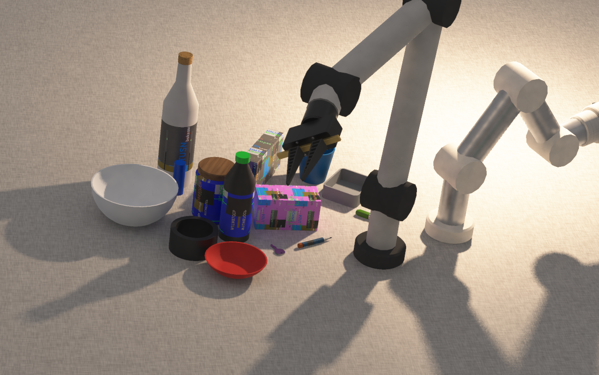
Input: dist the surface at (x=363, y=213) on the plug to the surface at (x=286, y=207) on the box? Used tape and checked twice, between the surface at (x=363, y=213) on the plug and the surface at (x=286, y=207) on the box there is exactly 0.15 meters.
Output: 0.15 meters
